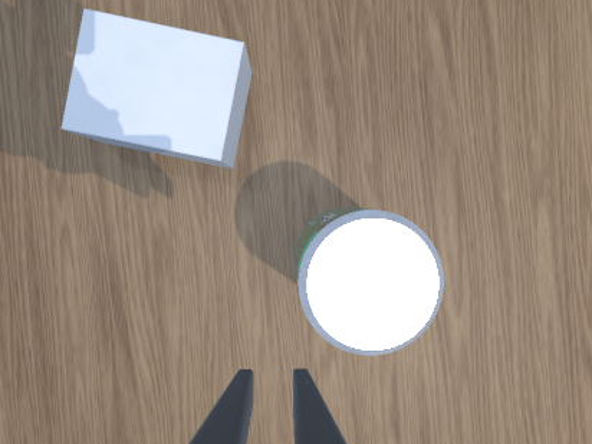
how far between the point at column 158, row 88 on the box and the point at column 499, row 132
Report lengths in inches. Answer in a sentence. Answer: From the point at column 158, row 88 on the box to the point at column 499, row 132 it is 10 inches.
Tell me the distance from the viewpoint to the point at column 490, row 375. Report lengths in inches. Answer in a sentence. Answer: Seen from the camera, the point at column 490, row 375 lies at a depth of 13 inches.
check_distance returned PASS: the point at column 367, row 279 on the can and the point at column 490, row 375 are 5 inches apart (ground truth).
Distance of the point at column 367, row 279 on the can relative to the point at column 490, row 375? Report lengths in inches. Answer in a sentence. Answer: A string stretched from the point at column 367, row 279 on the can to the point at column 490, row 375 would measure 5 inches.
